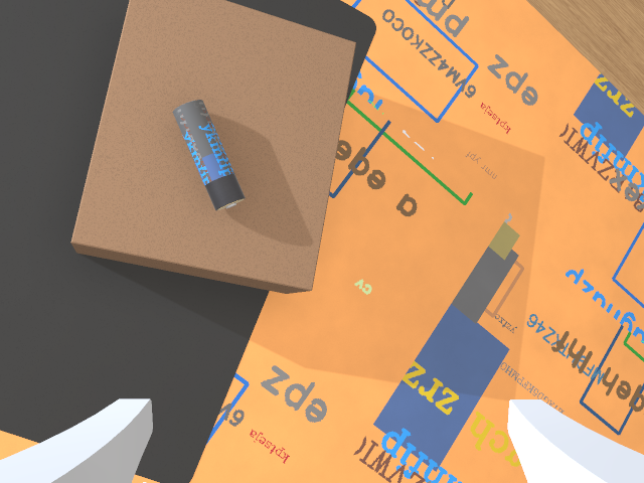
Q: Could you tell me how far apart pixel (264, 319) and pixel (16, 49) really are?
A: Roughly 0.269 m.
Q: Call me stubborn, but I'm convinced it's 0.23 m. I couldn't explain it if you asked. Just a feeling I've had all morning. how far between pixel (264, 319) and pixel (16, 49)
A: Roughly 0.269 m.
